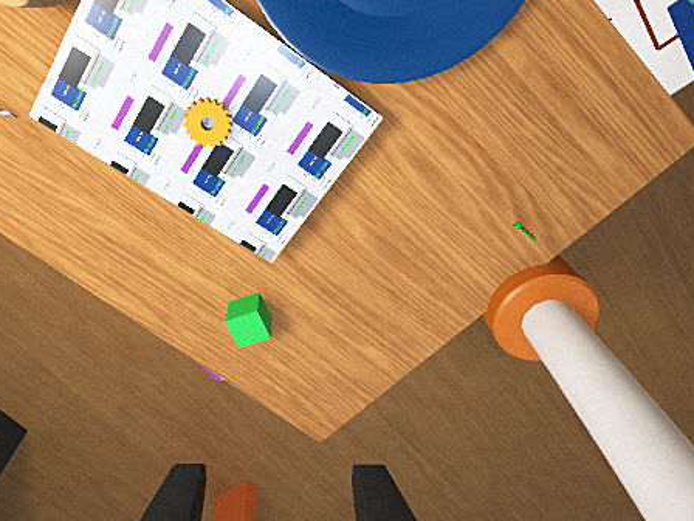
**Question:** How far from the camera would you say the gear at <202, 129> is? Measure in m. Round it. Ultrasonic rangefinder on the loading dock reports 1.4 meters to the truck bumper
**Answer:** 0.33 meters

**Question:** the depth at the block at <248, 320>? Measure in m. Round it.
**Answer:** 0.41 meters

